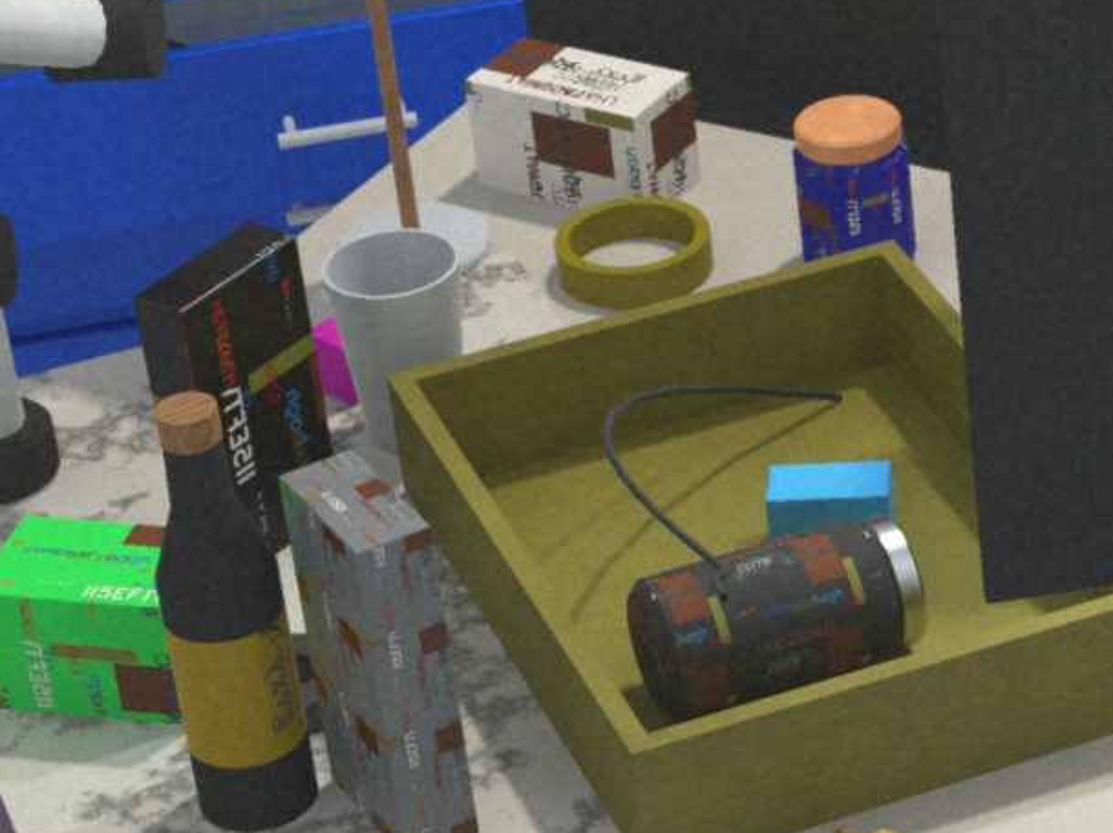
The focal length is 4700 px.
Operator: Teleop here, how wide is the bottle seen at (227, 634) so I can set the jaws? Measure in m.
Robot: 0.06
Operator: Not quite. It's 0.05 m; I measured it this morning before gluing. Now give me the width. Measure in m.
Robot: 0.05
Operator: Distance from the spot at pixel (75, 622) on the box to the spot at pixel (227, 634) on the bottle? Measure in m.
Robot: 0.14
